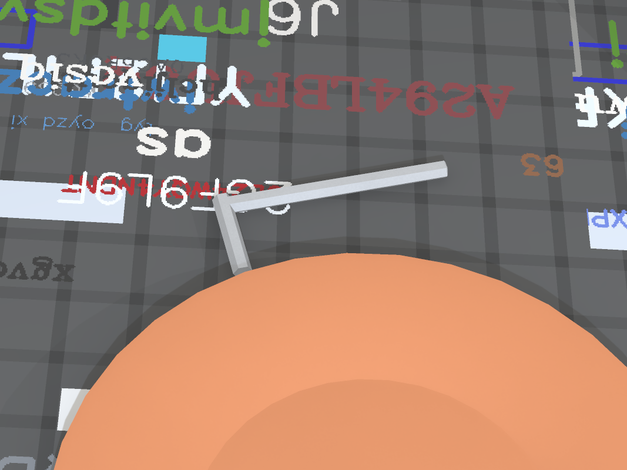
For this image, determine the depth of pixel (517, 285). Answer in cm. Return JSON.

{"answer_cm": 60.9}

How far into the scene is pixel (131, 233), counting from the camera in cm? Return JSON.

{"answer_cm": 61}

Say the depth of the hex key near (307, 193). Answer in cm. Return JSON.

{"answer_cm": 62}

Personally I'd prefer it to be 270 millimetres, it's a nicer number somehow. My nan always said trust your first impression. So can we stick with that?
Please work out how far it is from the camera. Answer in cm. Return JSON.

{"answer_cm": 62}

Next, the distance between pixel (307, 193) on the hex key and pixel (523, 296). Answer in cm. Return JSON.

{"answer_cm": 8.9}

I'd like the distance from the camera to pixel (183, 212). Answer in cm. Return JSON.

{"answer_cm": 61.7}

